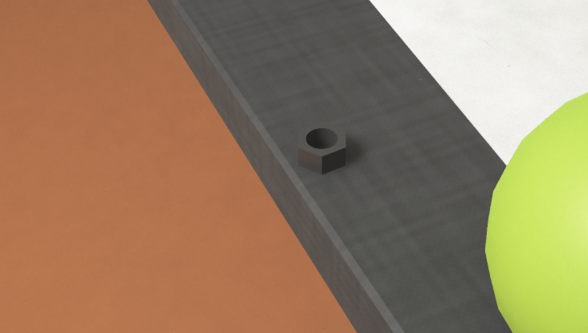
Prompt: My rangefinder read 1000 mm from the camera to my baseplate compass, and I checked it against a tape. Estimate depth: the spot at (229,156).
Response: It's 1594 mm away.

